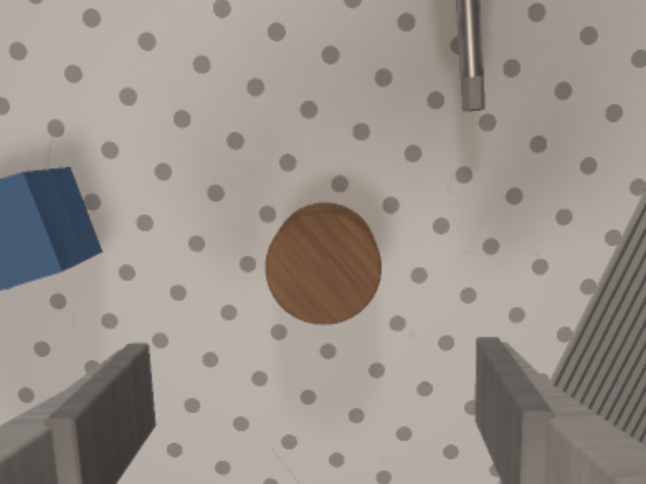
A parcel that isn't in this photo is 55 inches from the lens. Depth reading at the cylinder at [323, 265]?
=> 6.9 inches
